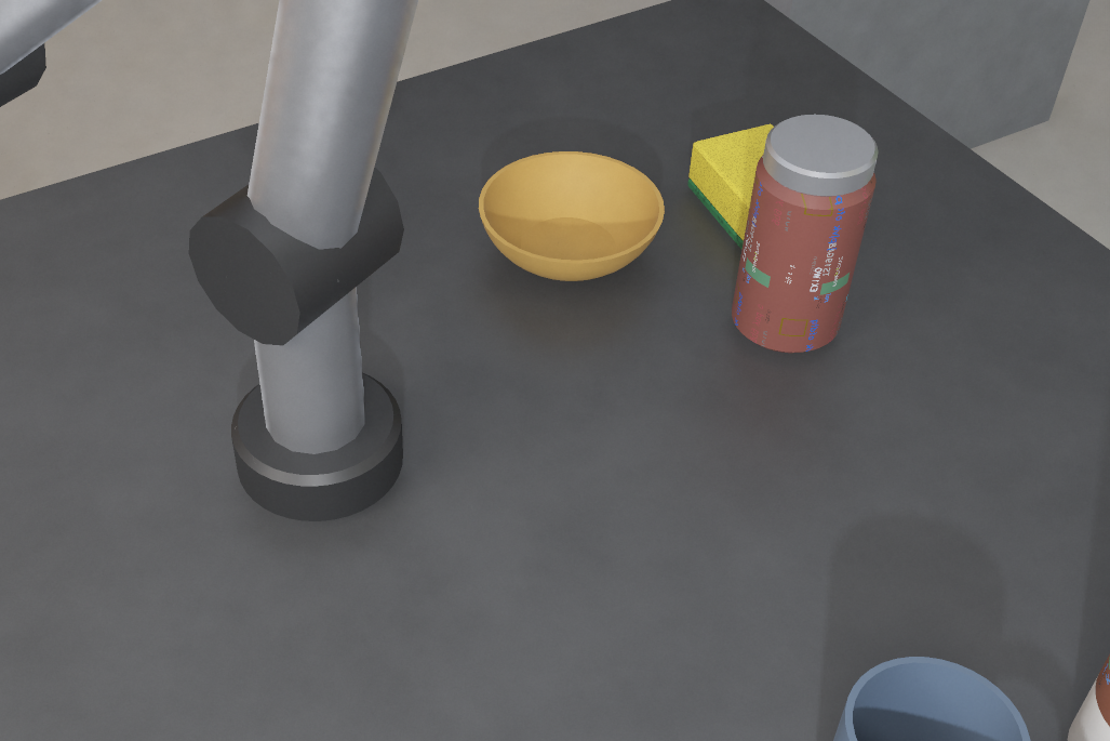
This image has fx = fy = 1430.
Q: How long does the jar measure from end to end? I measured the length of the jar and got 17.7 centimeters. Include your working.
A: Real size = 17.7 cm (from the question)
No estimate is needed, so the answer is 17.7 cm.
